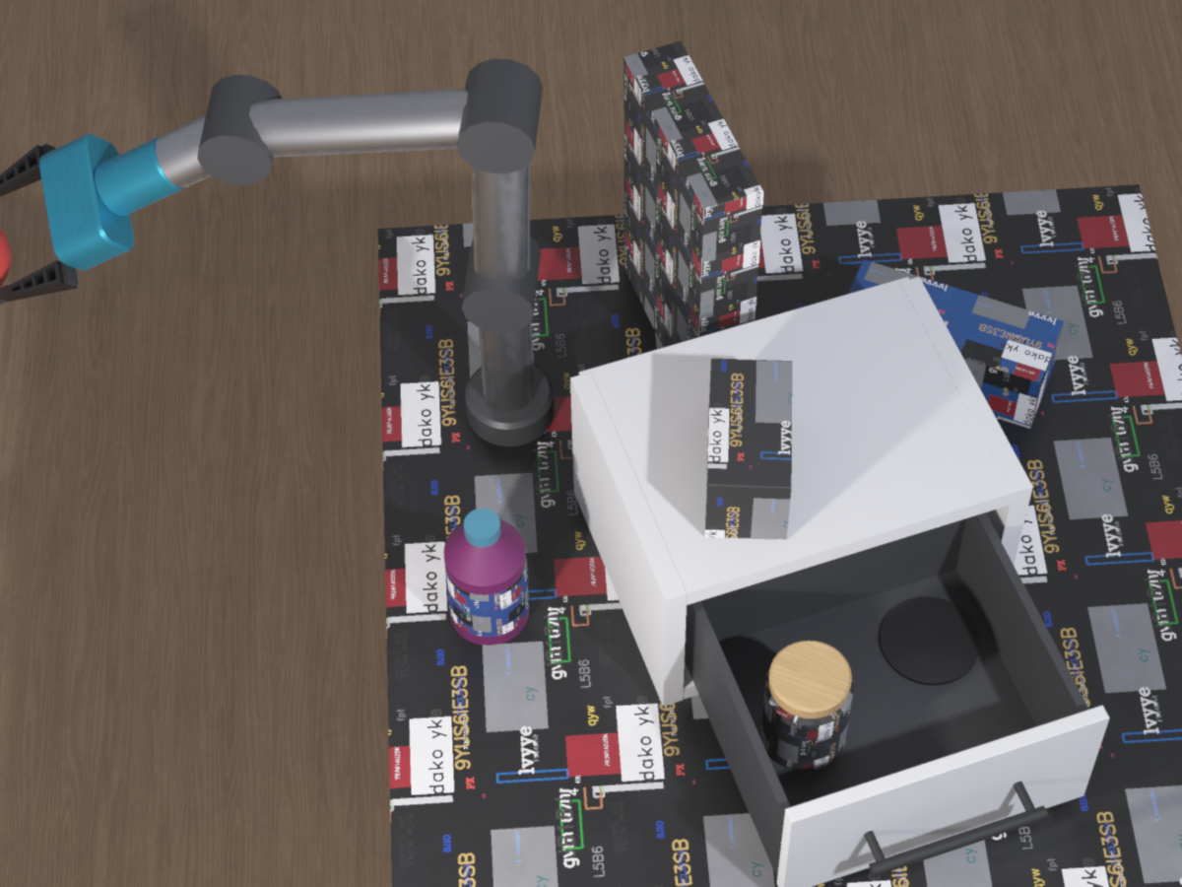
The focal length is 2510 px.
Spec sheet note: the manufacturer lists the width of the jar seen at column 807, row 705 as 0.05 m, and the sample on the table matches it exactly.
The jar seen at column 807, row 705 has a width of 0.05 m.
